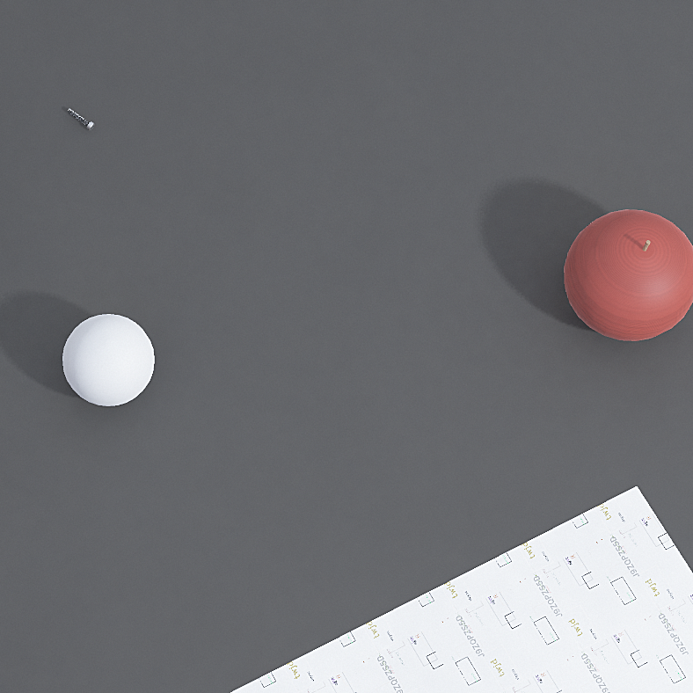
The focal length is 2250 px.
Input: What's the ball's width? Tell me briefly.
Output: Looks like 0.06 metres.
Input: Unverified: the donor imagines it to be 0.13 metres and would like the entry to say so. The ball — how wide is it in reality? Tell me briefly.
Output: Just about 0.06 metres.
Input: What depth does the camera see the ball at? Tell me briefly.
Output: Maybe 1.36 metres.
